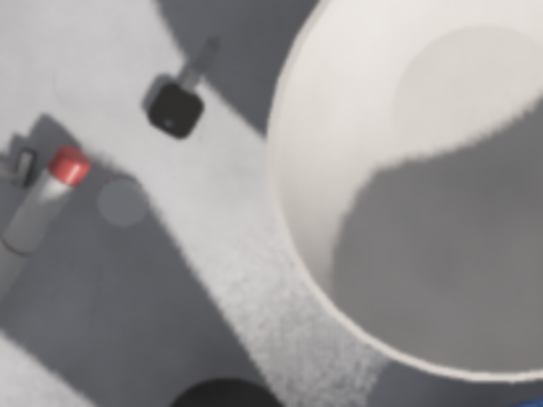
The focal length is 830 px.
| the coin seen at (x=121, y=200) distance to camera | 34.2 centimetres |
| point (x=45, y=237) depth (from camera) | 34.9 centimetres |
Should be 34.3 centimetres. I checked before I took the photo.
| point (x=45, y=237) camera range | 34.3 centimetres |
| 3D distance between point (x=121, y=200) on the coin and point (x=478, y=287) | 14.6 centimetres |
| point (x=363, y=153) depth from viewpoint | 32.5 centimetres |
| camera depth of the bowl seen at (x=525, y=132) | 32.8 centimetres |
